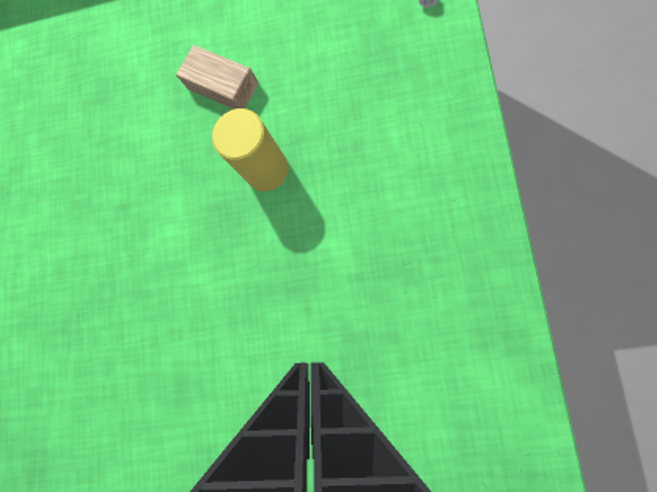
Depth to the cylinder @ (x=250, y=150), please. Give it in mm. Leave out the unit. 322
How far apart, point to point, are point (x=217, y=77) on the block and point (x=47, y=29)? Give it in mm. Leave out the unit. 210
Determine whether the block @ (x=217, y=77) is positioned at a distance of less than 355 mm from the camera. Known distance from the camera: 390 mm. no
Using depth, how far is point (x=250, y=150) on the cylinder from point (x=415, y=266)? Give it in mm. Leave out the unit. 146
